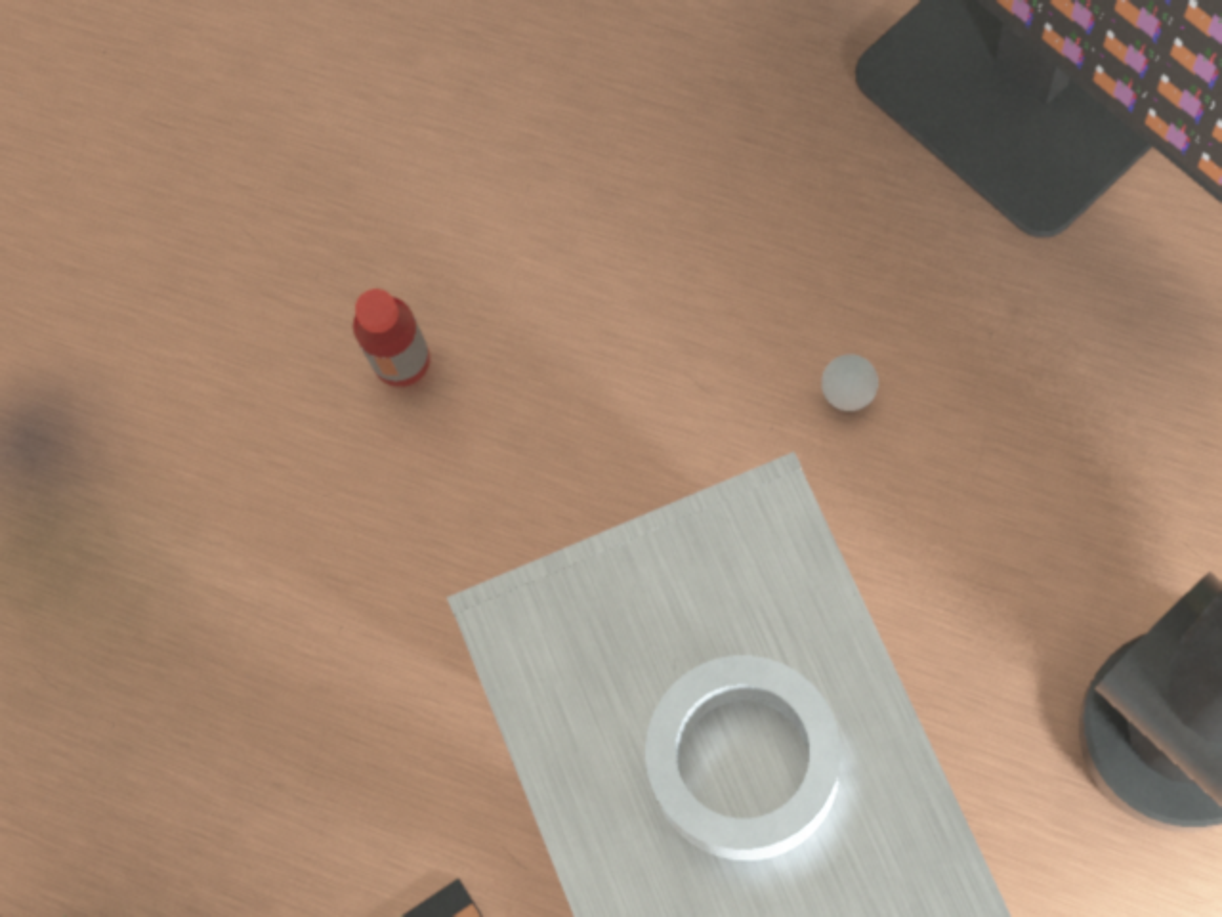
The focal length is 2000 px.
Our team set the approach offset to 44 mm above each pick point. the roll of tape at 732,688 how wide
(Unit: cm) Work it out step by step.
Distance ≈ 113.5 cm
Edge pixels: (646, 757), (839, 757)
Span in pixels = 839 − 646 = 193 px
True span = distance × span in pixels ÷ focal length = 113.5 × 193 ÷ 2000 = 11.0 cm
